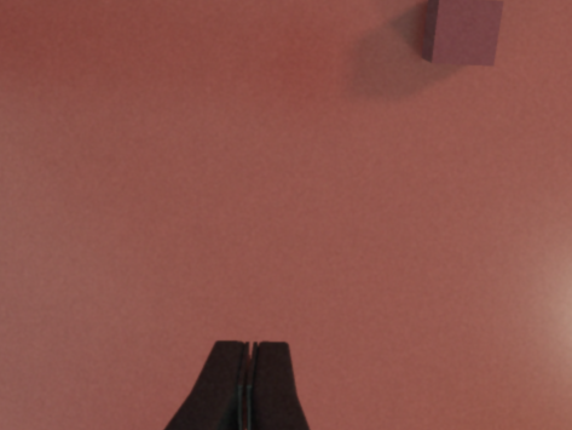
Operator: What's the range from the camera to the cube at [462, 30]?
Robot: 26.9 cm
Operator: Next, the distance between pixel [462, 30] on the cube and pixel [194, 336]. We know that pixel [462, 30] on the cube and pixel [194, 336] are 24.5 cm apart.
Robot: 24.5 cm
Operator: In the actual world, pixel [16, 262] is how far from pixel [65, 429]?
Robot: 13 cm
